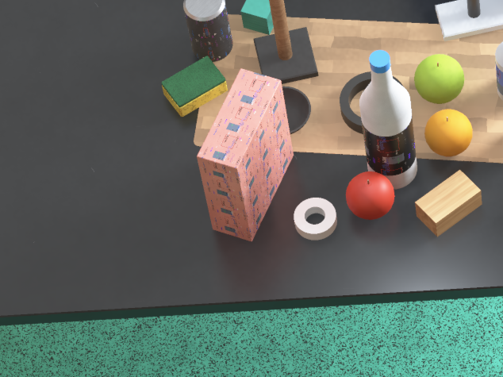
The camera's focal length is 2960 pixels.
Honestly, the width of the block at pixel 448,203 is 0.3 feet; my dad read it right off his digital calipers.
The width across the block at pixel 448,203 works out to 0.3 feet.
